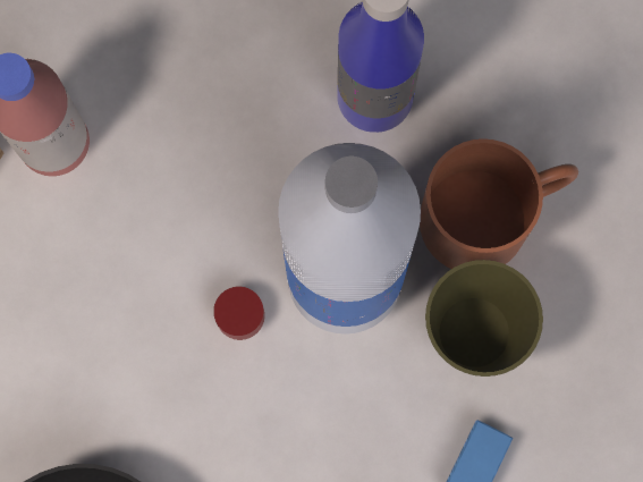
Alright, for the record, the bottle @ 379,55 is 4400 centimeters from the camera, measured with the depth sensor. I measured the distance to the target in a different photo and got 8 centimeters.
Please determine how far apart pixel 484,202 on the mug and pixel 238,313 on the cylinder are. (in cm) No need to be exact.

It comes to 21 centimeters.

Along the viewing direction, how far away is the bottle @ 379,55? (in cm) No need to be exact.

4400 centimeters can't be right. It looks like about 103 centimeters.

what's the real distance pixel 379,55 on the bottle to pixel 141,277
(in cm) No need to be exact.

Around 27 centimeters.

